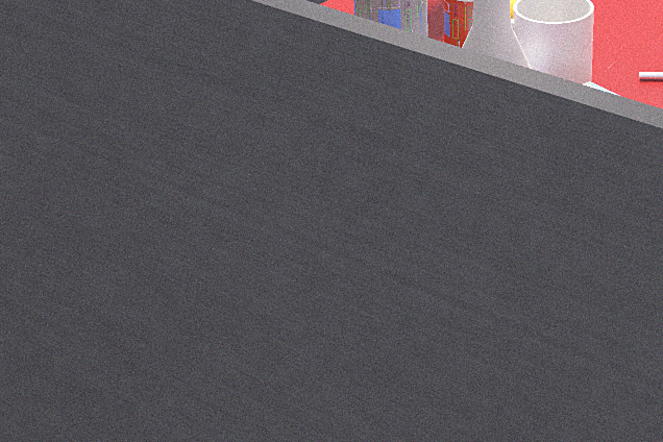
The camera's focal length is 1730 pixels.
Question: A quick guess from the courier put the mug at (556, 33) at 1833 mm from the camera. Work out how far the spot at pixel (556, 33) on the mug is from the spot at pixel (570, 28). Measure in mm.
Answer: 16 mm.

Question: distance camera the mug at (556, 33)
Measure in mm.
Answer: 1803 mm.

